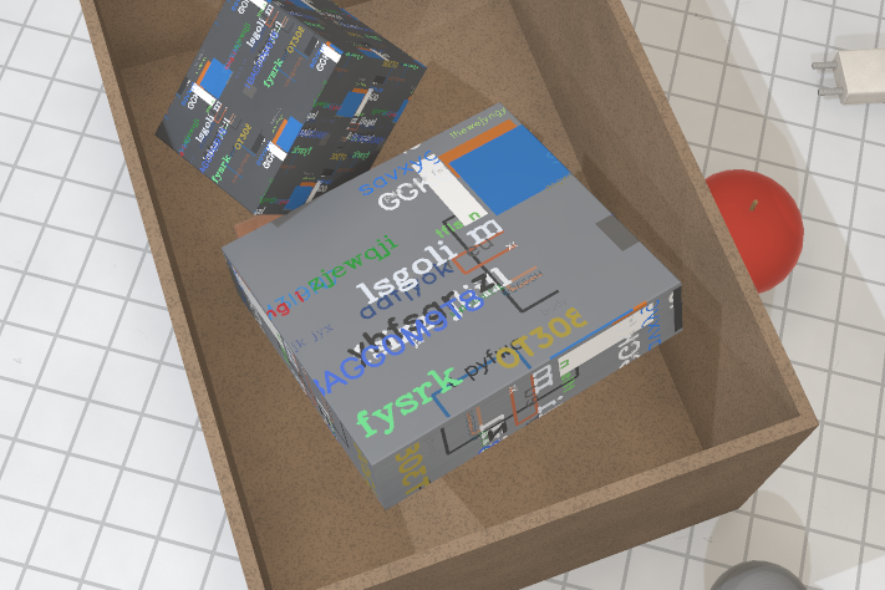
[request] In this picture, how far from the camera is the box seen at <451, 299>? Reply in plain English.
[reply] Relative to the camera, the box seen at <451, 299> sits at a depth of 69.2 cm.
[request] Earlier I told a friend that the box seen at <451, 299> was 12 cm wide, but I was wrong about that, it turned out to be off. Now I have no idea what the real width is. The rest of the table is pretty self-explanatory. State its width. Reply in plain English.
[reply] The box seen at <451, 299> measures 17 cm across.
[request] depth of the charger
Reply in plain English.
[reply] Measured from the camera, the charger is 91.8 cm away.
